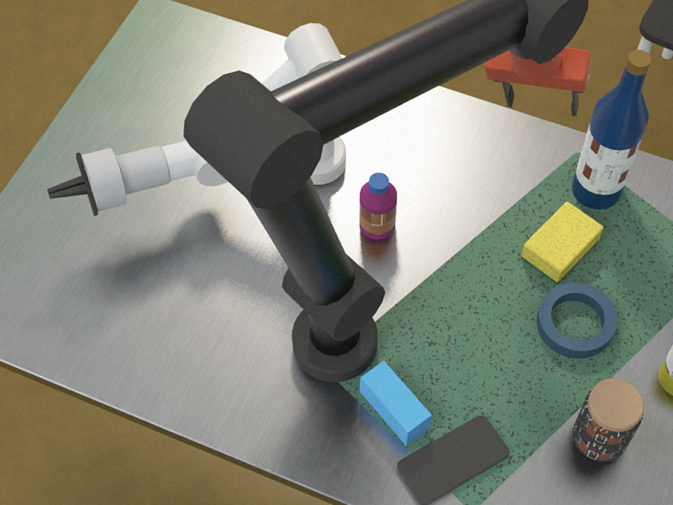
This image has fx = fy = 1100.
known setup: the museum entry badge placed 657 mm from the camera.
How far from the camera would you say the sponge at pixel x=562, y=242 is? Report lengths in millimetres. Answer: 1610 mm.
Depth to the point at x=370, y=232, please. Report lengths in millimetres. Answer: 1651 mm.
